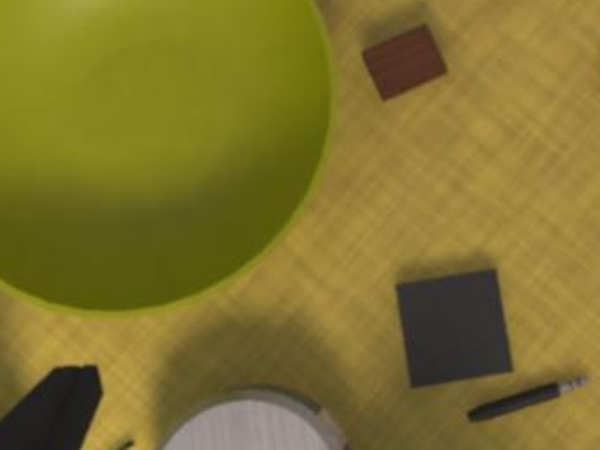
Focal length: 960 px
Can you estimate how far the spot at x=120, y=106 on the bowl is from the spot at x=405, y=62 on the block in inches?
5.2 in
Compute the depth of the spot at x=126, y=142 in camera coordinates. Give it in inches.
17.8 in
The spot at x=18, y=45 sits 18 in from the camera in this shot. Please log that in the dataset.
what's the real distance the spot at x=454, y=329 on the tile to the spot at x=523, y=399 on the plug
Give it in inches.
1.7 in
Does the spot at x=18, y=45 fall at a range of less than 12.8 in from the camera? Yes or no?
No
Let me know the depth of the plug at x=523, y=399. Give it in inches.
16.7 in
